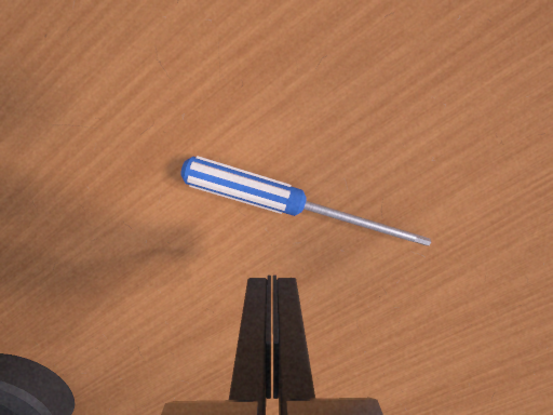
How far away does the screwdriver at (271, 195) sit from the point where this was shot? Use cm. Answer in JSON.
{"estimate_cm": 12}

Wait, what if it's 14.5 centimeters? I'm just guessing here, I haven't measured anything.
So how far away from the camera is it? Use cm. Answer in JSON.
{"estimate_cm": 12}

